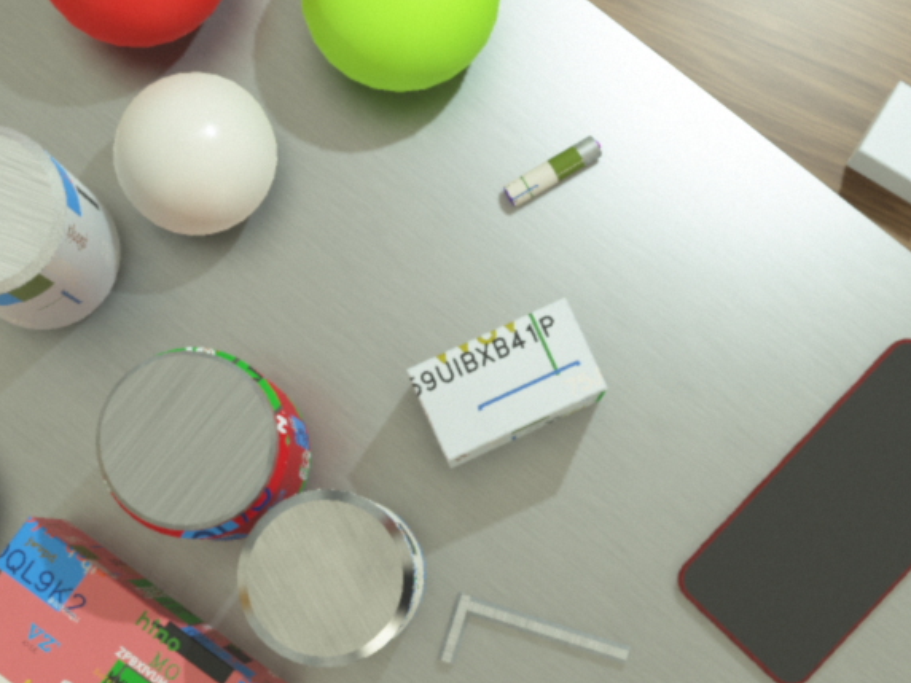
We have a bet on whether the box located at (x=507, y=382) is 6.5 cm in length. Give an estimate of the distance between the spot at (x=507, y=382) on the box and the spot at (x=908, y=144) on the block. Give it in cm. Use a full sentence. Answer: The spot at (x=507, y=382) on the box and the spot at (x=908, y=144) on the block are 20 cm apart.
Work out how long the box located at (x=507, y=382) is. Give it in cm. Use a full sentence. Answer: The span of the box located at (x=507, y=382) along its longest direction is 6.9 cm.
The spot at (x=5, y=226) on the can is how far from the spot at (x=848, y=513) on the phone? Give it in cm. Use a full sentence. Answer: The segment joining the spot at (x=848, y=513) on the phone and the spot at (x=5, y=226) on the can has a length of 36.7 cm.
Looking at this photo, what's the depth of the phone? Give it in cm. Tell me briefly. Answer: The phone sits 90.1 cm from the camera.
